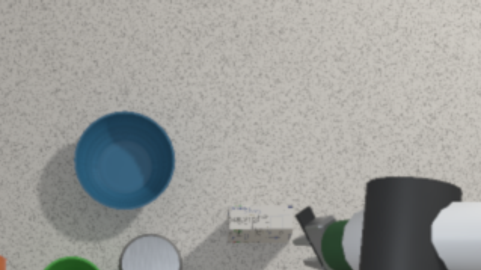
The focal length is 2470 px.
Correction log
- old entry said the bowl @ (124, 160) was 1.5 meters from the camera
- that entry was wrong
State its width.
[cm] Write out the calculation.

Depth: about 295.0 cm
Endpoints: (74, 160), (174, 160)
Size in the image = 174 - 74 = 100 px
Physical size = depth * size in the image / focal length = 295.0 * 100 / 2470 = 11.9 cm
